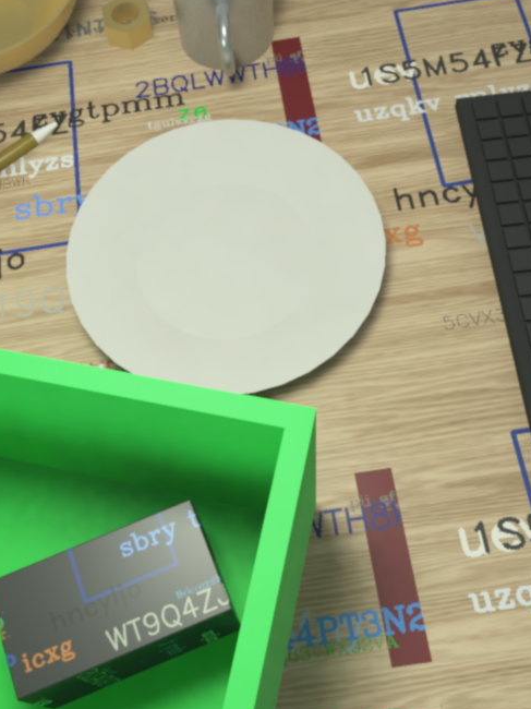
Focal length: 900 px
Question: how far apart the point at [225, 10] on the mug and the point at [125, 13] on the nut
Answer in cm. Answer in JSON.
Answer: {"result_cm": 13}

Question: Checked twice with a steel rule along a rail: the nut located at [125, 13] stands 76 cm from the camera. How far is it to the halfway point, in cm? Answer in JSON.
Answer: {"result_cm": 38}

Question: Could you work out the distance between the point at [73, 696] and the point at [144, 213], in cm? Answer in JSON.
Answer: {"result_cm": 34.2}

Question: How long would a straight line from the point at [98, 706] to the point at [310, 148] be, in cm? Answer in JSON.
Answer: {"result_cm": 41.3}

